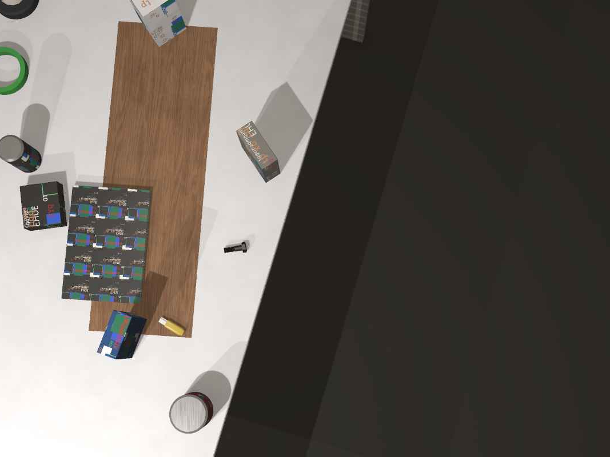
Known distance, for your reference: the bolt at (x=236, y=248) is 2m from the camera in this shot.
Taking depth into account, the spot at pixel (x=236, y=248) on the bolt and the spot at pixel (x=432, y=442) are 1.18m apart.
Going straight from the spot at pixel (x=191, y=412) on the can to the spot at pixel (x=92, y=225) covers 0.44m.
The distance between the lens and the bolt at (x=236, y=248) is 2m.
